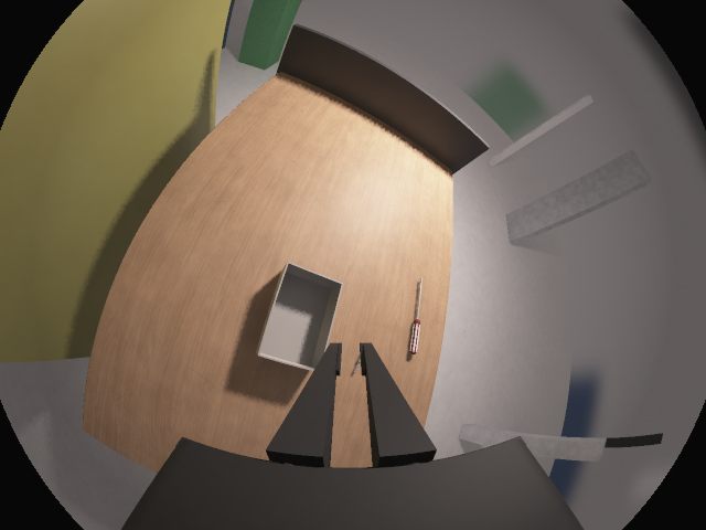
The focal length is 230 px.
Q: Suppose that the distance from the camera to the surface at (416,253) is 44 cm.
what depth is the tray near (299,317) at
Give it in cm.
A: Roughly 30.7 cm
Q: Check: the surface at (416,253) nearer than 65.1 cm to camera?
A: Yes
